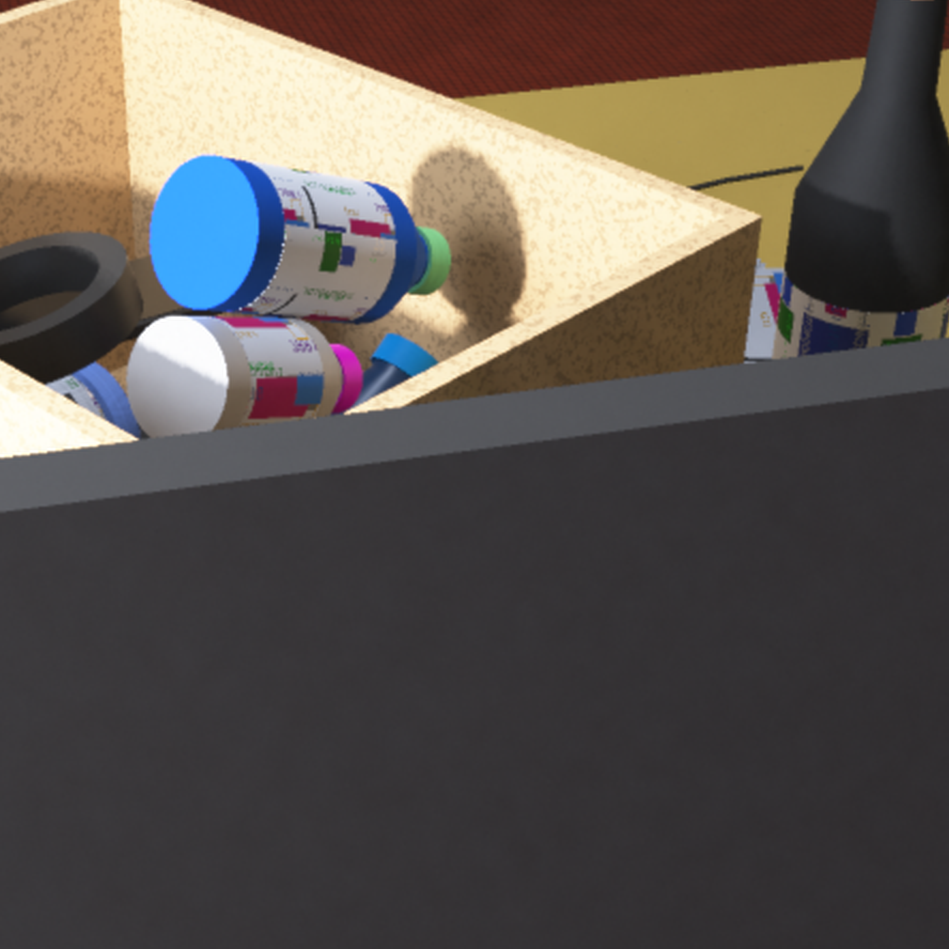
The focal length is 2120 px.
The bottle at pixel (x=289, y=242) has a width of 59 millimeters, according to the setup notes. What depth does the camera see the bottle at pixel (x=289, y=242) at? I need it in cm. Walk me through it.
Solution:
Real size = 5.9 cm (as stated)
Endpoints: (290, 318), (311, 172)
Size in the image = sqrt((311 - 290)^2 + (318 - 172)^2) = 148 px
Distance from the camera = focal length * real size / size in the image = 2120 * 5.9 / 148 = 84.5 cm
